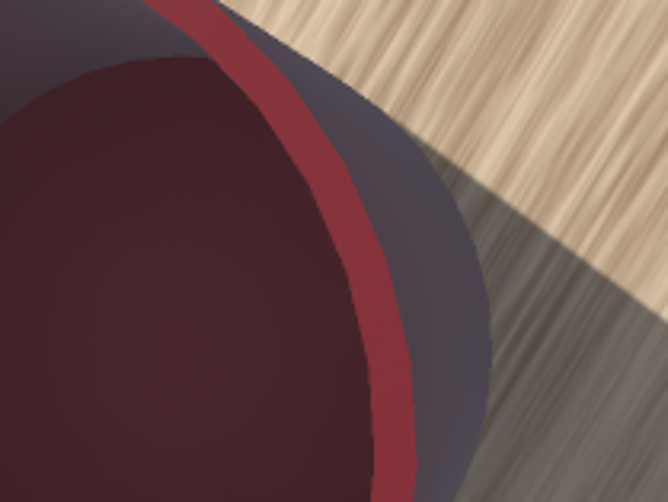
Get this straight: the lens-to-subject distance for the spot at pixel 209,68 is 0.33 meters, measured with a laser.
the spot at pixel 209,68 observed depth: 0.33 meters
